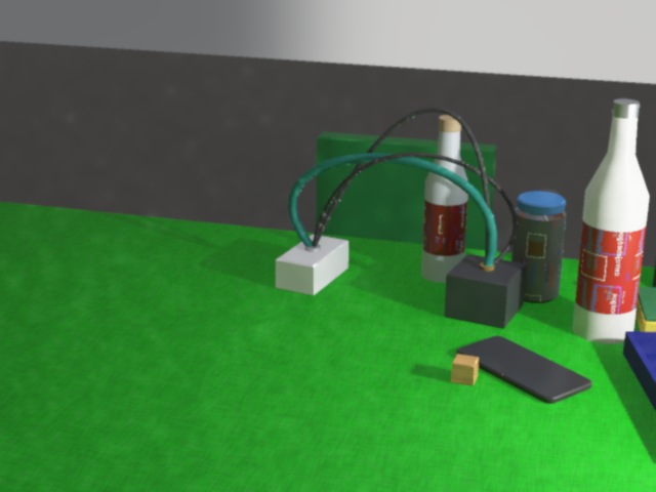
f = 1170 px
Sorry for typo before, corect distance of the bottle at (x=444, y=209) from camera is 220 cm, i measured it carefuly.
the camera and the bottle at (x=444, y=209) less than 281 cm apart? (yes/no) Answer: Yes.
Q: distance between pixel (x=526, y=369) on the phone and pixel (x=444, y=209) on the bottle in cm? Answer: 43
